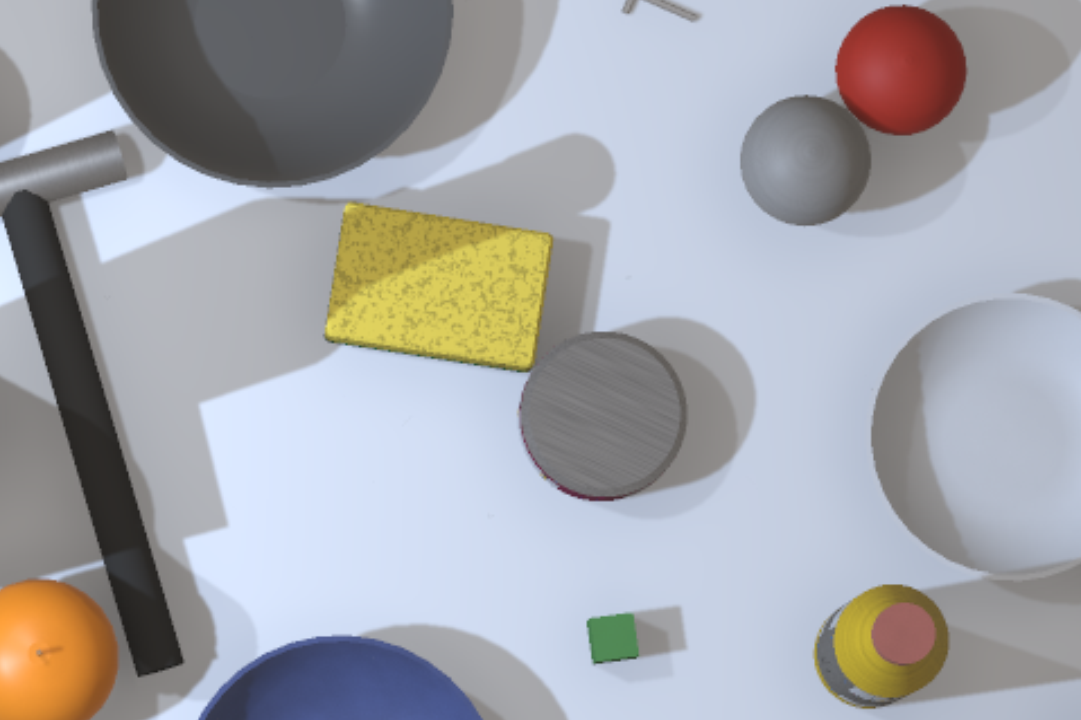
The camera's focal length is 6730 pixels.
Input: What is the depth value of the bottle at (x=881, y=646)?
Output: 3.29 m
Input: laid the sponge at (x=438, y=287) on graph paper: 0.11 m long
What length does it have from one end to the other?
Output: 0.11 m
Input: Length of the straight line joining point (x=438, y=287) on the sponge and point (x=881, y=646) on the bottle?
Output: 0.32 m
